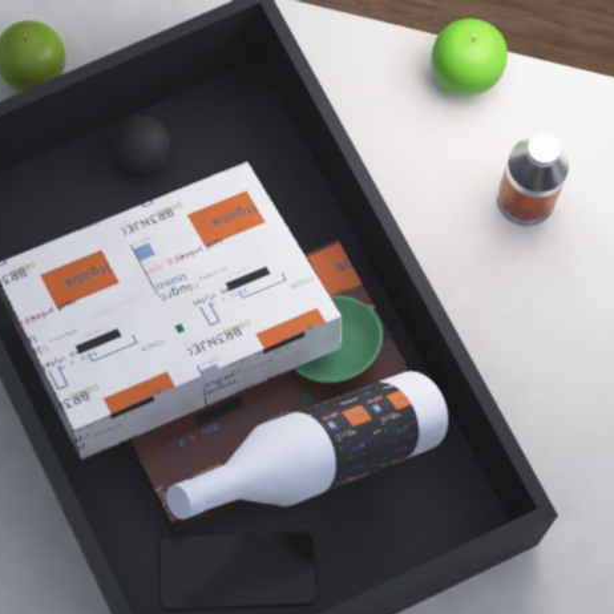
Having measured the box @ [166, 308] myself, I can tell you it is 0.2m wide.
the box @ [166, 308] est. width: 0.2m
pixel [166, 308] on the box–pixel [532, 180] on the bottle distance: 0.3m
